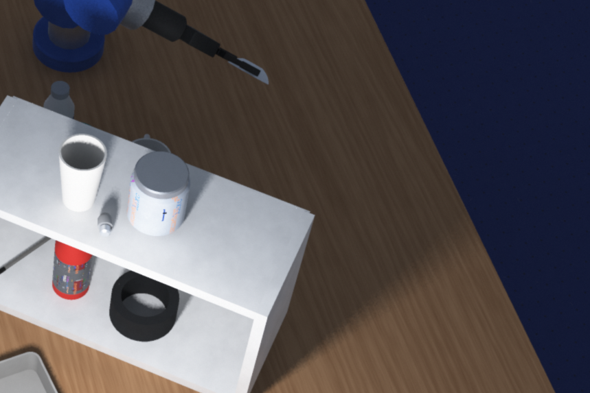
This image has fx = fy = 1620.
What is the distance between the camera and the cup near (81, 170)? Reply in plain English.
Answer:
That's 2.27 m.
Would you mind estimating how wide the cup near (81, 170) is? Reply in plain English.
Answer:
0.06 m, roughly.
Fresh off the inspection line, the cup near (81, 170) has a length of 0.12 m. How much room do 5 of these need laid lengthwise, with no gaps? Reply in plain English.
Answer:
That would be 0.6 m.
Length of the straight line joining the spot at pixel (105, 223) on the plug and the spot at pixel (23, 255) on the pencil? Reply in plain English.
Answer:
Straight line: 0.32 m.
